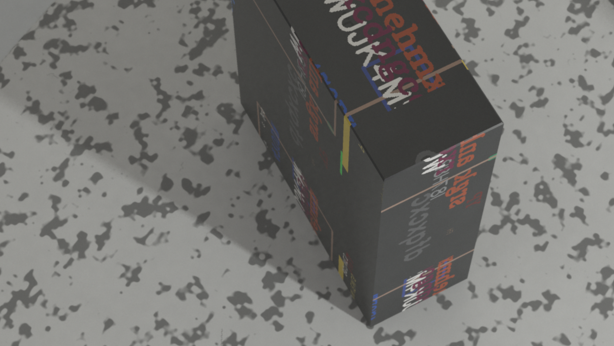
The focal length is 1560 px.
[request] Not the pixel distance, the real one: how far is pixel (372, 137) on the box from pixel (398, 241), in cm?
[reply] The 3D distance between pixel (372, 137) on the box and pixel (398, 241) comes to 8.6 centimeters.
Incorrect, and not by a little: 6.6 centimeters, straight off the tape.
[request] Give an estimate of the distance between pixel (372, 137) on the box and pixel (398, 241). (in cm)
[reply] A straight line from pixel (372, 137) on the box to pixel (398, 241) would be 6.6 centimeters long.
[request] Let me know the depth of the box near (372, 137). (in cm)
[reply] The distance between the lens and the box near (372, 137) is 54.8 centimeters.
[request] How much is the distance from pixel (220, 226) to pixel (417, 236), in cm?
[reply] Going straight from pixel (220, 226) to pixel (417, 236) covers 12.1 centimeters.
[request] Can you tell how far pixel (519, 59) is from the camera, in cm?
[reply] Pixel (519, 59) has a depth from the camera of 73.2 centimeters.
